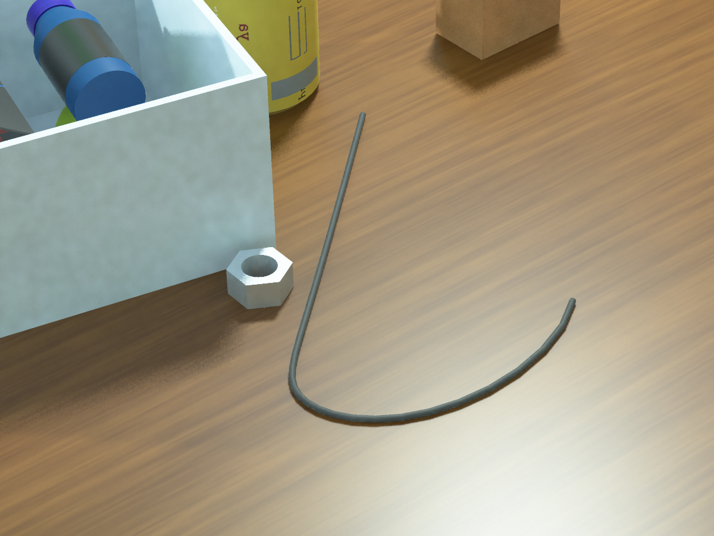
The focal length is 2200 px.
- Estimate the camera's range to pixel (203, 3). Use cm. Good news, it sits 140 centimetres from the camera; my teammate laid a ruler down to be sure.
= 140
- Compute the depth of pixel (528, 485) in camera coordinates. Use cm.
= 123.7
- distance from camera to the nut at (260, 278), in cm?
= 136.2
